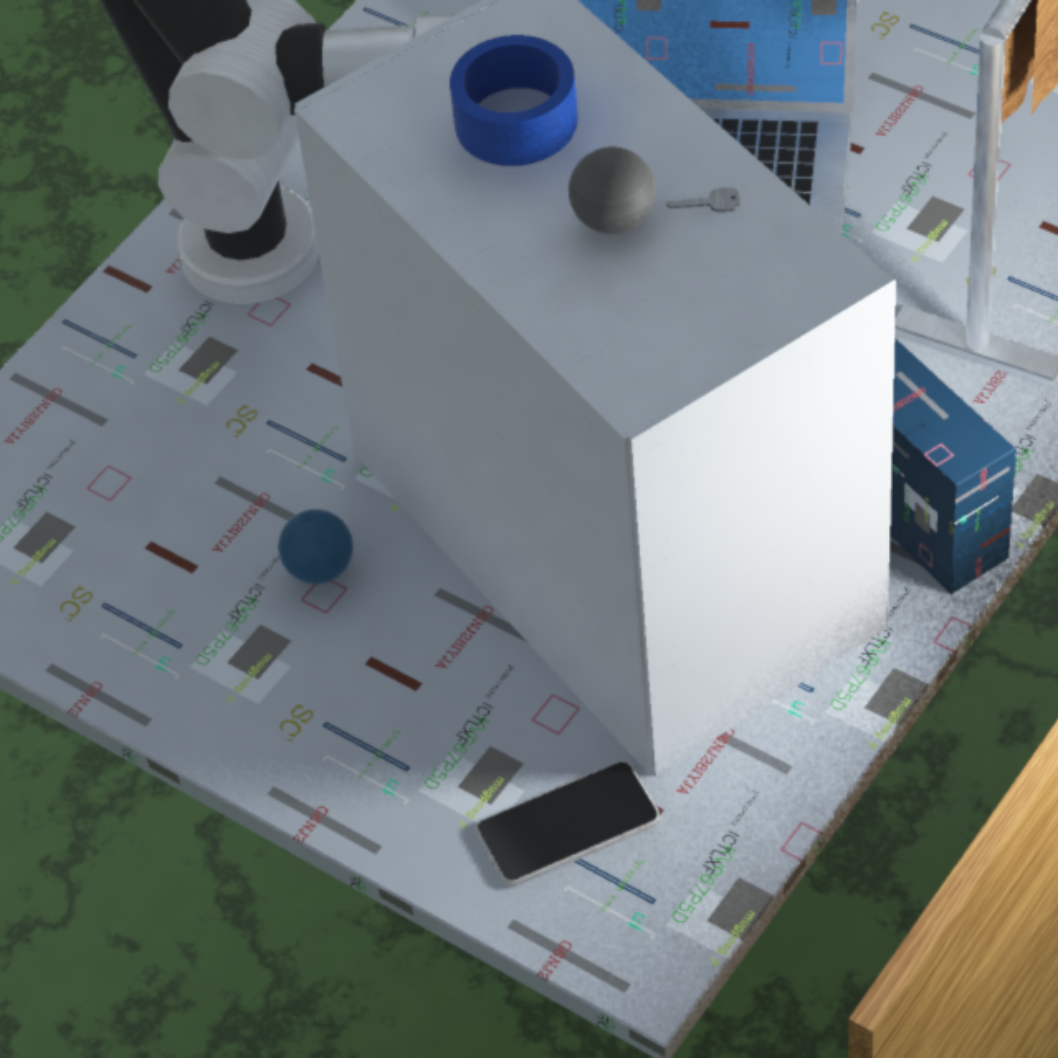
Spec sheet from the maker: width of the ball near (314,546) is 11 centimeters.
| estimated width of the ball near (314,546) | 11 centimeters |
